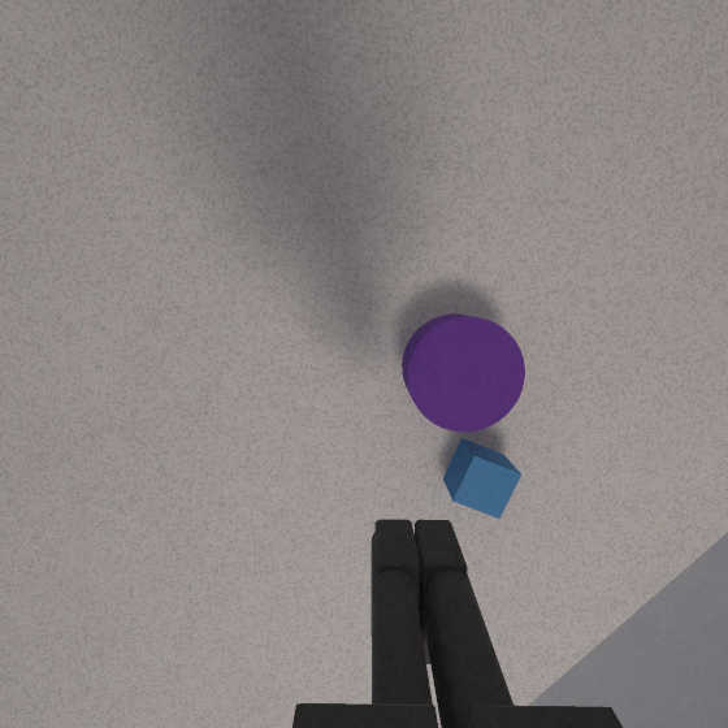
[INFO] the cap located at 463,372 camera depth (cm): 17.8
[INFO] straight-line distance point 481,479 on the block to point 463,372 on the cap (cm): 5.1
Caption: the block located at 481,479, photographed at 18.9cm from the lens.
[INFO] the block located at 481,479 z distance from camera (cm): 18.9
